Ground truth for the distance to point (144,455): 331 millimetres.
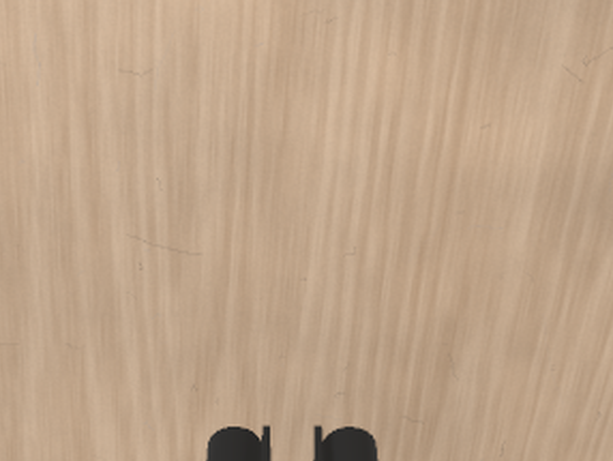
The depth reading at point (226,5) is 266 millimetres.
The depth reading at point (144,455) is 331 millimetres.
